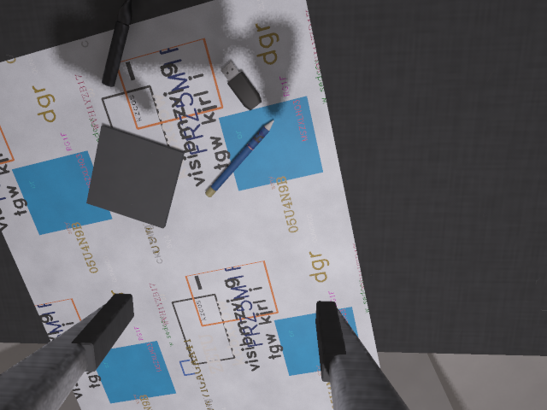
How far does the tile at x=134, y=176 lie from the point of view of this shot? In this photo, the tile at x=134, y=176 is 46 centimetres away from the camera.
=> 46 centimetres
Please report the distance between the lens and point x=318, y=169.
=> ~45.1 centimetres
